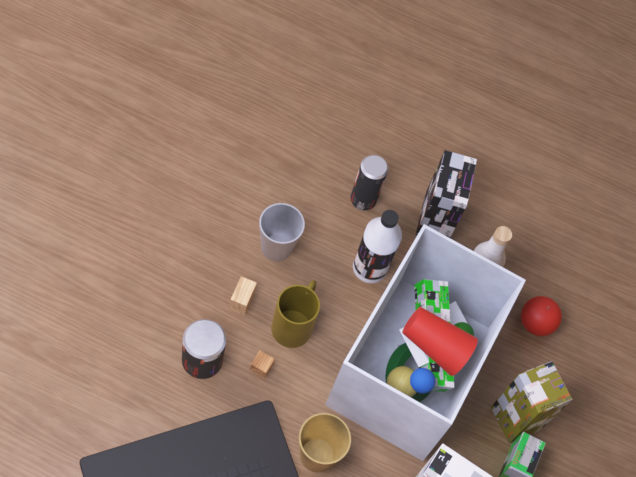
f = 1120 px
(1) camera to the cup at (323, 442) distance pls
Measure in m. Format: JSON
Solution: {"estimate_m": 1.98}
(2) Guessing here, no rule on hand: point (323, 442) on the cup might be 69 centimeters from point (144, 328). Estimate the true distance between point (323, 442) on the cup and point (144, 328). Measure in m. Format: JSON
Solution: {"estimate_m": 0.38}
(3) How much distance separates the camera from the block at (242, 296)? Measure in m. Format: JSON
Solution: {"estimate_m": 2.04}
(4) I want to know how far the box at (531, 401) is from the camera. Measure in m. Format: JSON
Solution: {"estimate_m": 1.88}
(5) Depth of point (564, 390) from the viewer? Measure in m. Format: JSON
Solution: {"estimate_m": 1.89}
